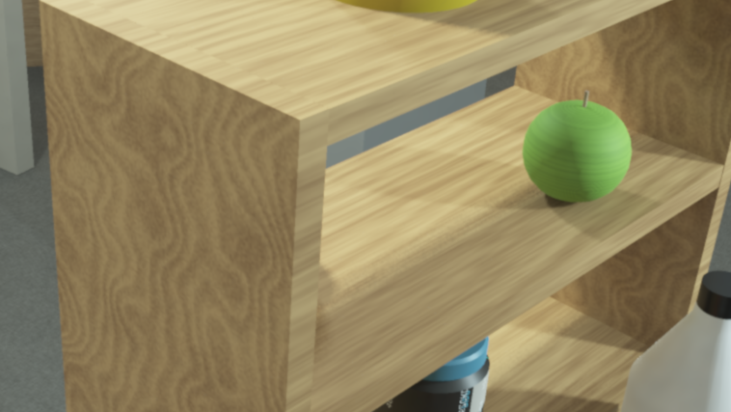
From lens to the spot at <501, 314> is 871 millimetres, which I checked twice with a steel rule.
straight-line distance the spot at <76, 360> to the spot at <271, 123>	318 millimetres
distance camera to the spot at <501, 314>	871 millimetres
